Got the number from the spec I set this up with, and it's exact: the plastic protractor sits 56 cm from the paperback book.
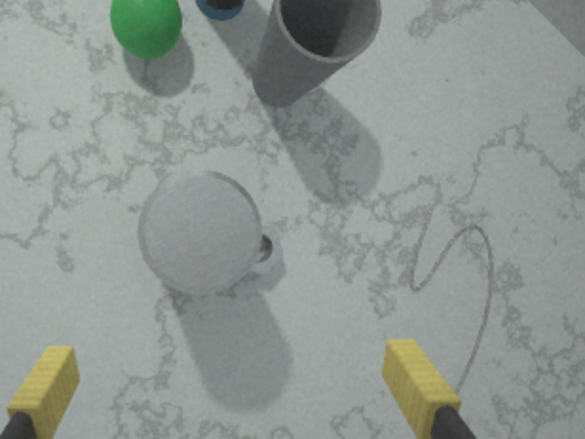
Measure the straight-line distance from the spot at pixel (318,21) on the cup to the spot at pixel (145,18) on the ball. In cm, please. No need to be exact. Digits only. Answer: 13
